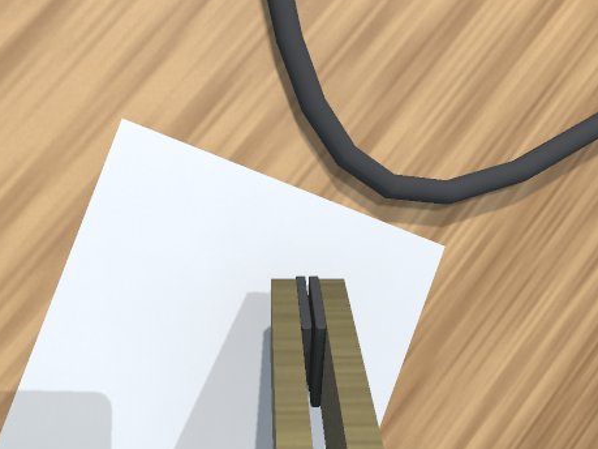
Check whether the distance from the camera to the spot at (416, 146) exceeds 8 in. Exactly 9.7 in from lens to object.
Yes.
